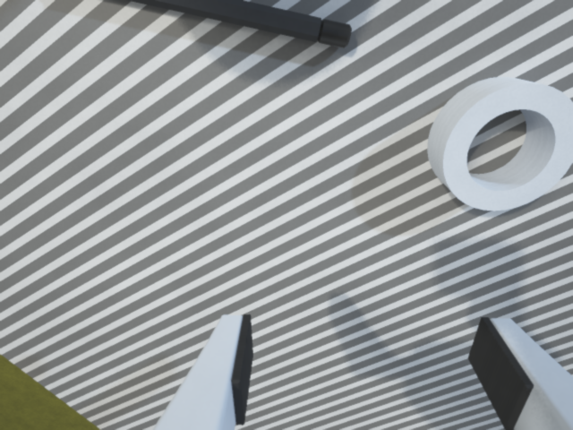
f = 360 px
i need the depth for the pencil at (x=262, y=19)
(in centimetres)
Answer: 12.8 centimetres.
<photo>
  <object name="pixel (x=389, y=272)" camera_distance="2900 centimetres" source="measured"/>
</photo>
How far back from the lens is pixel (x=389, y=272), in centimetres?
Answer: About 18.6 centimetres, going by the photo. Is 2900 centimetres a typo?
